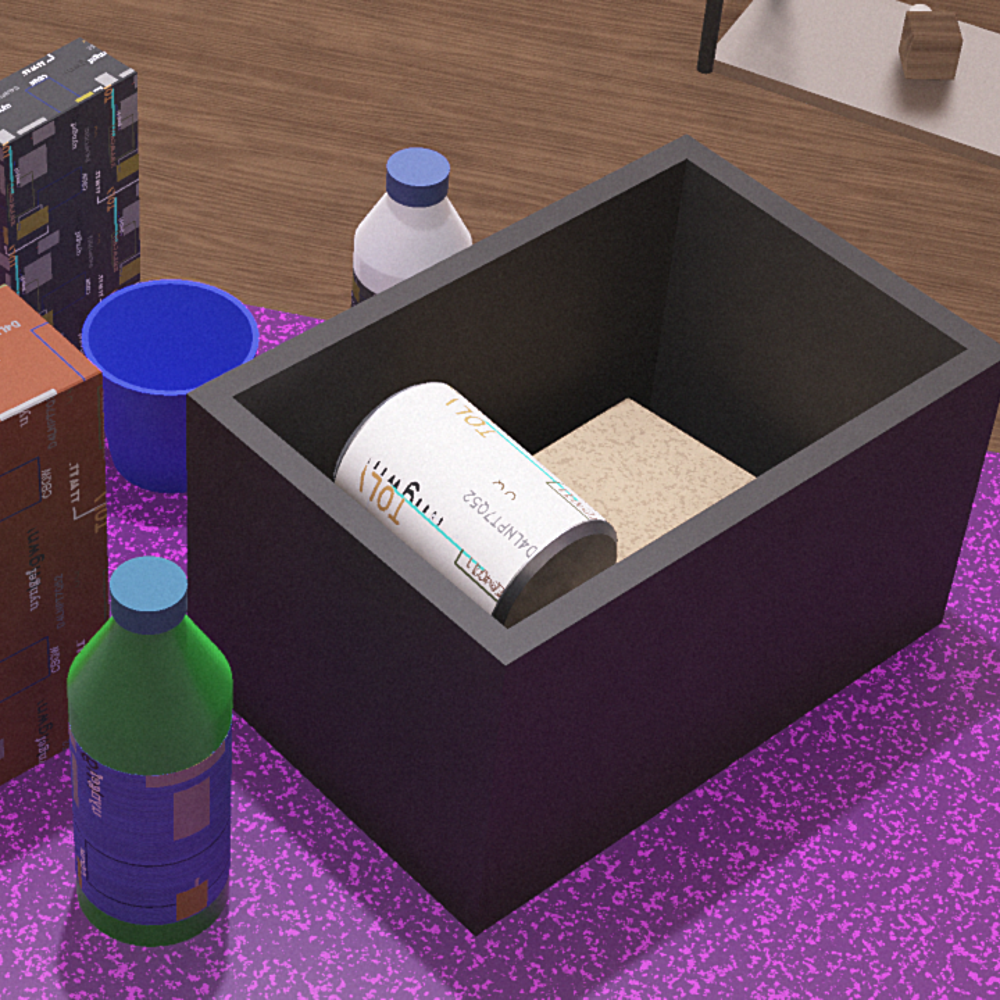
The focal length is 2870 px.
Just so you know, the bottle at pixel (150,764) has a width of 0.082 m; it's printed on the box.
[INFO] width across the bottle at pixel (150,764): 0.082 m
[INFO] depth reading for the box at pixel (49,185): 1.738 m
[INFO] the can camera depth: 1.522 m
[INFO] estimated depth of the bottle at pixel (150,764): 1.439 m
